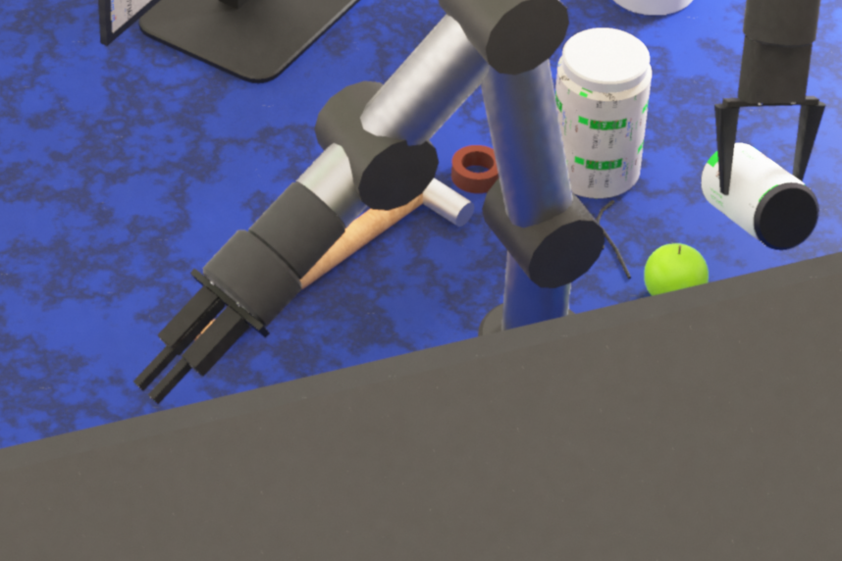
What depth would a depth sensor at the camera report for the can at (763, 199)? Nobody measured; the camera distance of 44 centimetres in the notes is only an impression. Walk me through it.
Real span ≈ 6.5 cm
Opposite edges: (738, 224), (782, 168)
Span in pixels = √((782 − 738)² + (224 − 168)²) = 71 px
Focal length ≈ 2890 px
Depth = focal length × real span / span in pixels = 2890 × 6.5 / 71 = 264.6 cm
